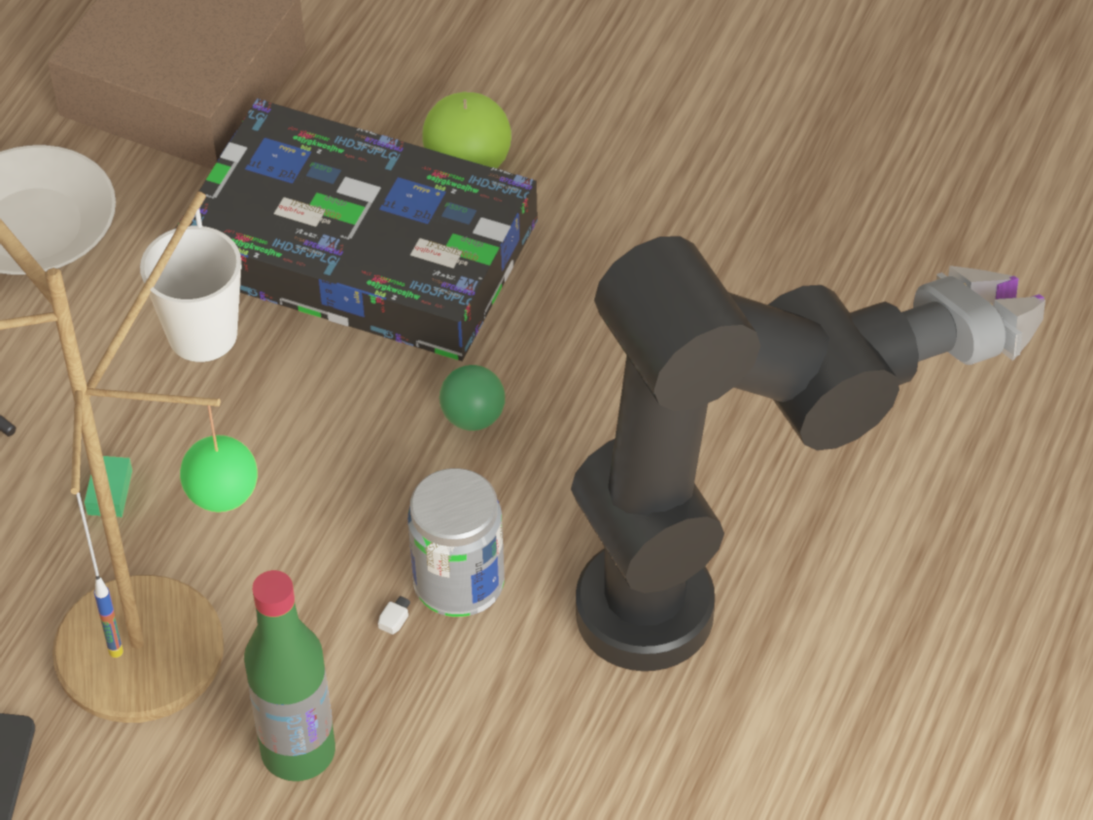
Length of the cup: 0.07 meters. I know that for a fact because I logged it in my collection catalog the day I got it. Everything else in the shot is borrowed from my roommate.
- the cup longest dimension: 0.07 meters
